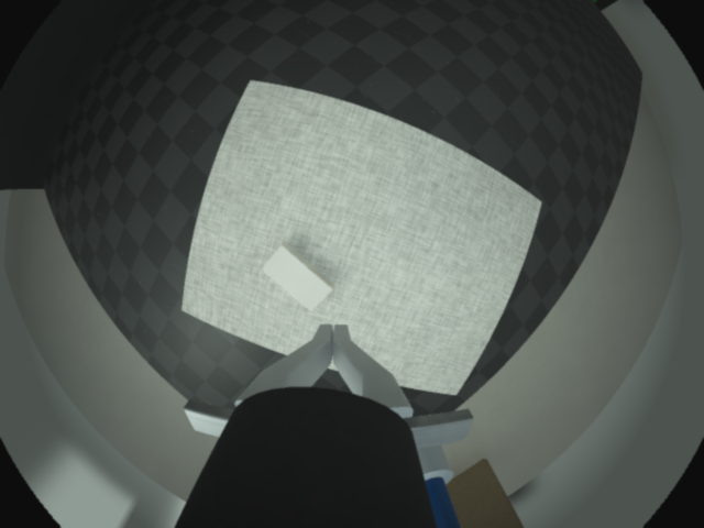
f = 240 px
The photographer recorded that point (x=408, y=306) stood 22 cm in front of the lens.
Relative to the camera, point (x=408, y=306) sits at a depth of 22 cm.
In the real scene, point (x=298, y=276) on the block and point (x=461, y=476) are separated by 241.6 cm, point to point.
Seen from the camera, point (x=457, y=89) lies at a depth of 18.3 cm.
